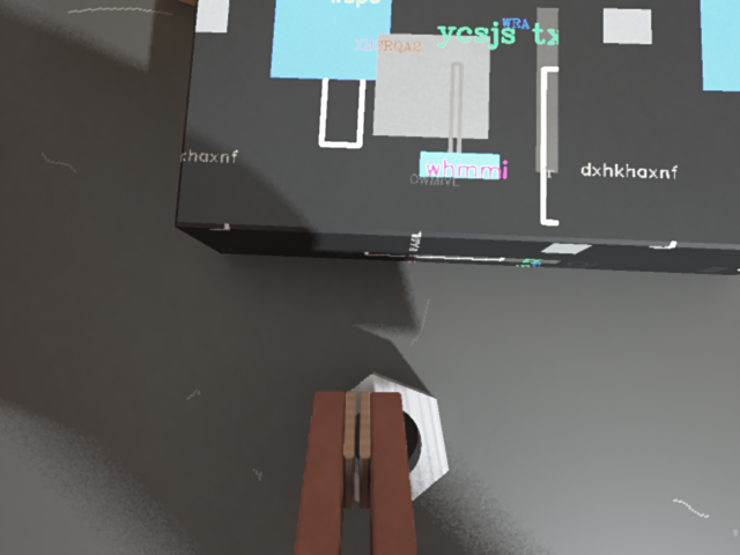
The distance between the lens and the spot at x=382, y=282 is 13.3 centimeters.
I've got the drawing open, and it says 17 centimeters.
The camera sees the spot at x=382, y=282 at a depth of 17 centimeters.
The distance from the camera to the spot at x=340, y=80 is 13.7 centimeters.
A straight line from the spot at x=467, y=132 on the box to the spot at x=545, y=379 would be 7.9 centimeters long.
